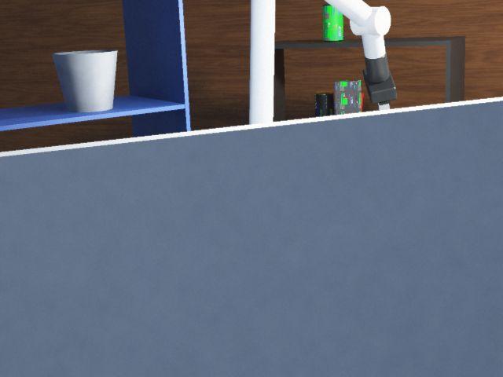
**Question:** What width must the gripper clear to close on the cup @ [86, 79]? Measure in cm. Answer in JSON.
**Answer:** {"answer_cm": 7}

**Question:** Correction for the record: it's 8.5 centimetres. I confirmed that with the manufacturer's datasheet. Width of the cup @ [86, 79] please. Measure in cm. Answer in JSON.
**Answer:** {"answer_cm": 8.5}

